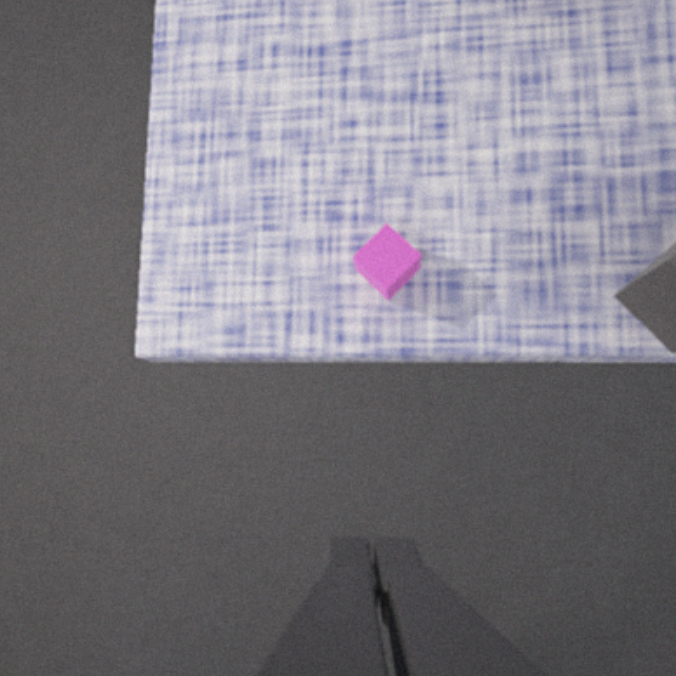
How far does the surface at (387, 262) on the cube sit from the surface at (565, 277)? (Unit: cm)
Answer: 11.5cm
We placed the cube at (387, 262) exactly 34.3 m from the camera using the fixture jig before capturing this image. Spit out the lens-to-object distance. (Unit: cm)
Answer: 34.3 m can't be right. It looks like about 34.3cm.
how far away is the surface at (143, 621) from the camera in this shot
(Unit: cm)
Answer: 104.1cm
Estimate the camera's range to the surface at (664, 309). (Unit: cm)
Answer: 31.5cm
